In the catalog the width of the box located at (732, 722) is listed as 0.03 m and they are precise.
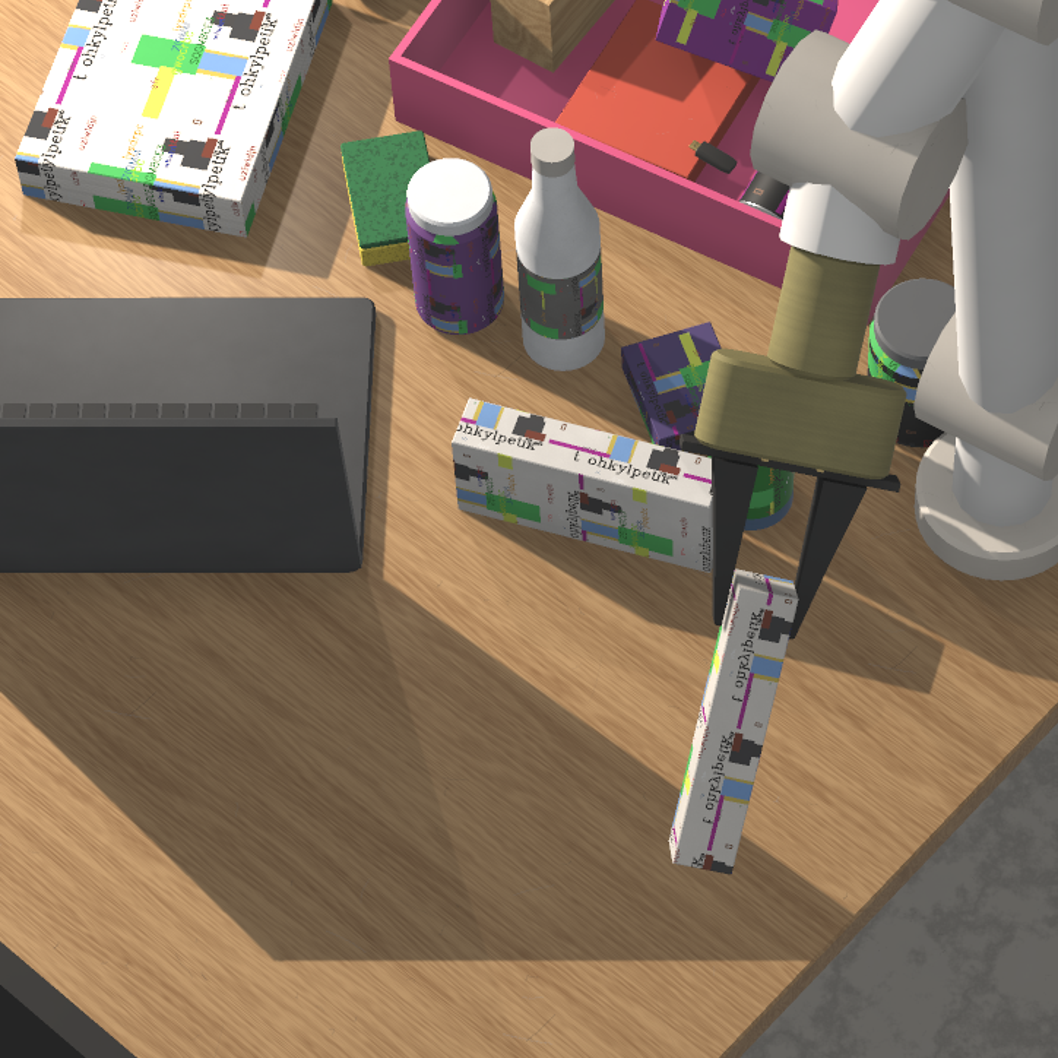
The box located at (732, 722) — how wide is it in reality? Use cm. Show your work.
True size = 3.0 cm (given)
There's nothing to calculate: the width is 3.0 cm.
